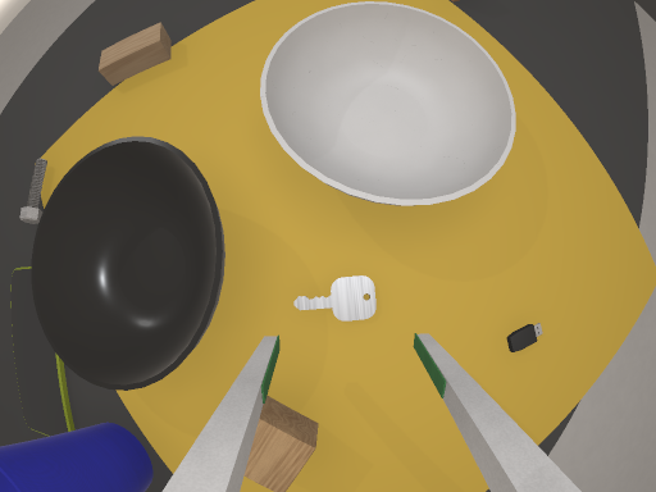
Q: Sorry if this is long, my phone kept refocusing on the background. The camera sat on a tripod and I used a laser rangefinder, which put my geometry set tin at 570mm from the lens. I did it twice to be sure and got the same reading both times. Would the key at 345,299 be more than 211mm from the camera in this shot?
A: no
